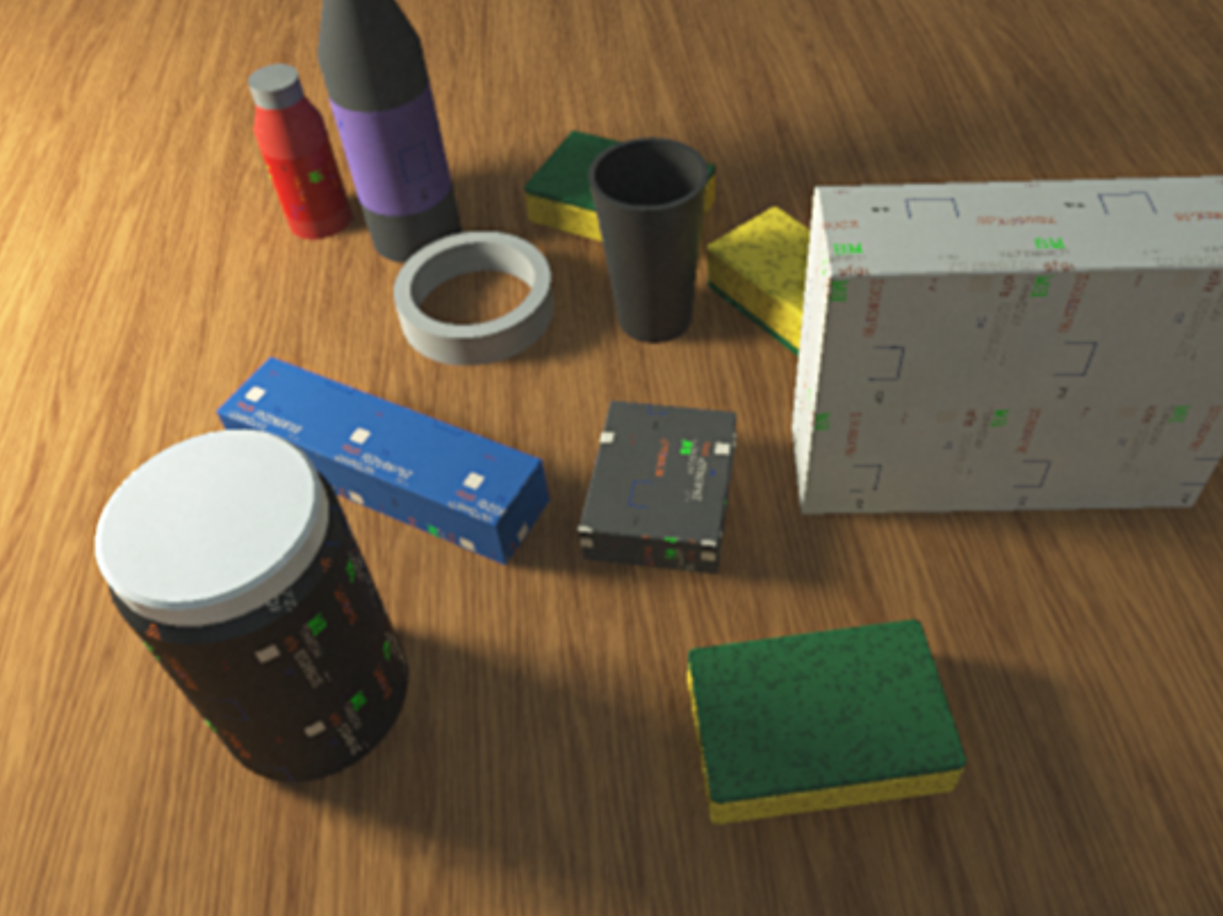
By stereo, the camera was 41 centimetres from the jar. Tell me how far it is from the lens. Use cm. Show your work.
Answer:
Depth = 41.0 cm (as stated)
Answer: 41.0 cm
